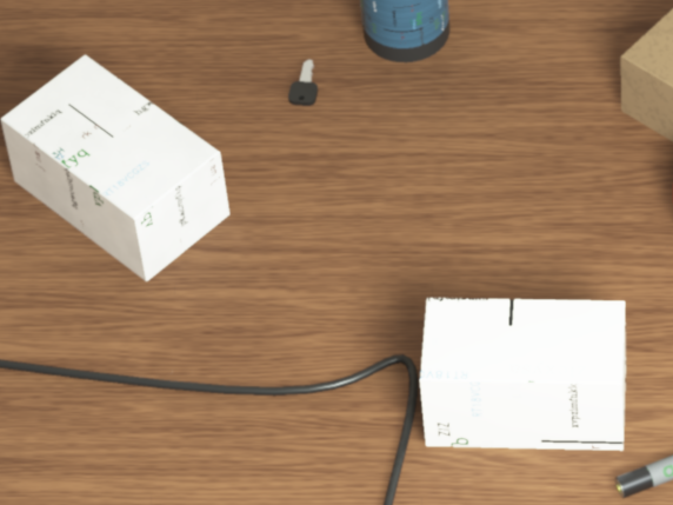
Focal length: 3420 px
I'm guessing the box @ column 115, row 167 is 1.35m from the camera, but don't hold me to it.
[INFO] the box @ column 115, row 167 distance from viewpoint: 2.26m.
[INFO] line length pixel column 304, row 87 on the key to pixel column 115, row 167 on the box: 0.18m.
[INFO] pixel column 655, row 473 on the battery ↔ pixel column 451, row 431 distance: 0.13m.
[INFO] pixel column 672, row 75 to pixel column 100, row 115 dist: 0.38m.
